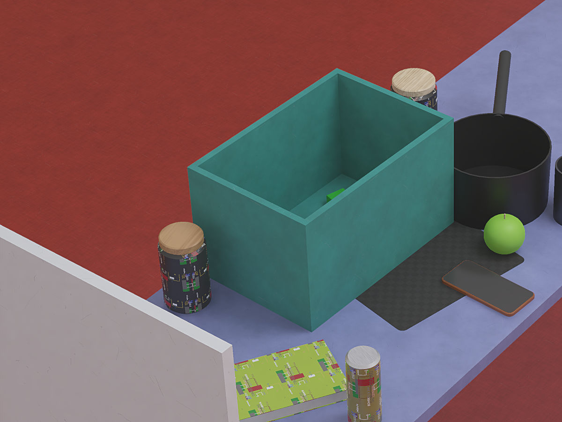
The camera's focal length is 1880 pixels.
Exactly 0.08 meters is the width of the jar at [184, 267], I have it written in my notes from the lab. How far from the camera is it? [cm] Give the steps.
Real span = 8.0 cm (from the question)
Opposite edges: (160, 270), (207, 265)
Span in the image = √((207 - 160)² + (270 - 265)²) = 47 px
Depth = focal length · real span / span in the image = 1880 · 8.0 / 47 = 320.0 cm
